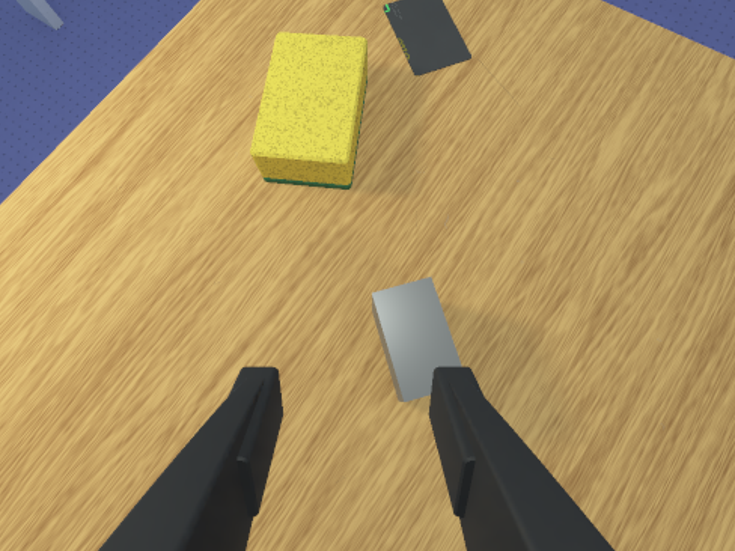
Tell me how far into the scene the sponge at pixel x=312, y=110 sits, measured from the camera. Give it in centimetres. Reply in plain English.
Somewhere near 28.7 cm.
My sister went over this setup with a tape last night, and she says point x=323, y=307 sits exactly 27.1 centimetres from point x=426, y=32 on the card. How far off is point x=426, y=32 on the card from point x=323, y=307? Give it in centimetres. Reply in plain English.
27.1 cm
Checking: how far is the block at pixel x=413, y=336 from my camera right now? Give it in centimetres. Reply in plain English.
The depth is 22 cm.
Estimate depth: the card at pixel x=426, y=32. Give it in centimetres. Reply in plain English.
That's 35.8 cm.
